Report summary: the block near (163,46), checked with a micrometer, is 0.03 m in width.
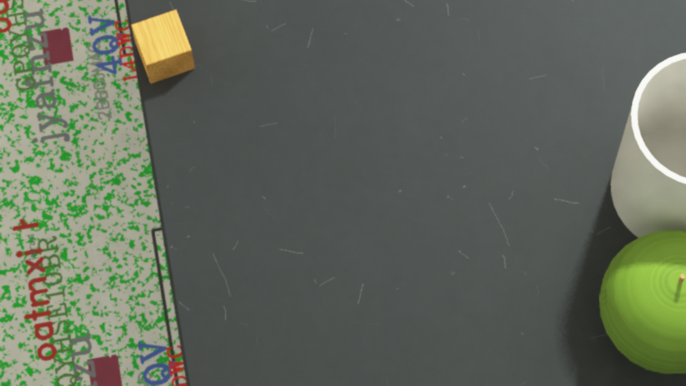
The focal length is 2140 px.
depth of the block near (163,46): 1.31 m
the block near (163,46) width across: 0.03 m
